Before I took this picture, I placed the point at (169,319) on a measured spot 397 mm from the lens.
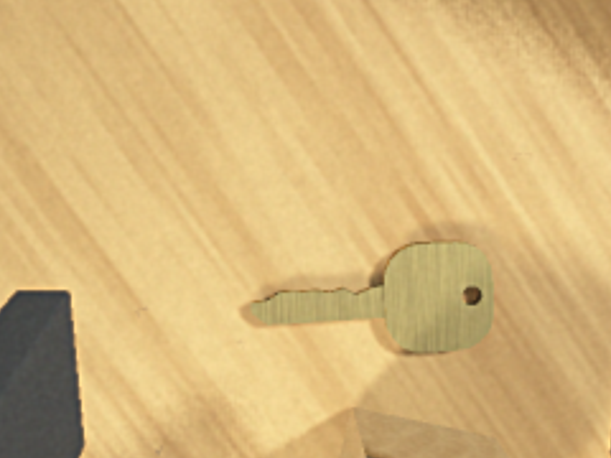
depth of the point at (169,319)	397 mm.
